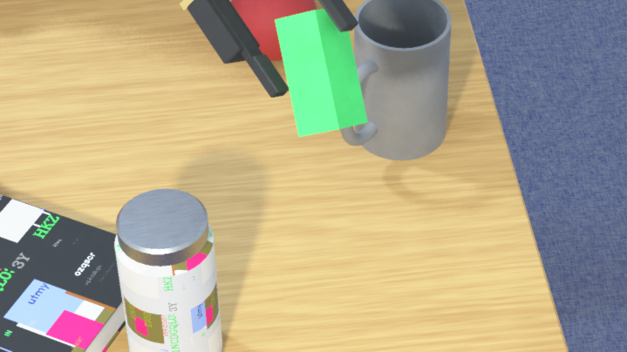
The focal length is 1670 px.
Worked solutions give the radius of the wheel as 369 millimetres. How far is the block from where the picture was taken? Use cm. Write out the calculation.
Actual size ≈ 4.0 cm
Opposite edges: (287, 77), (355, 63)
Size in pixels = sqrt((355 - 287)^2 + (77 - 63)^2) = 69 px
Distance = focal length * actual size / size in pixels = 1670 * 4.0 / 69 = 96.8 cm
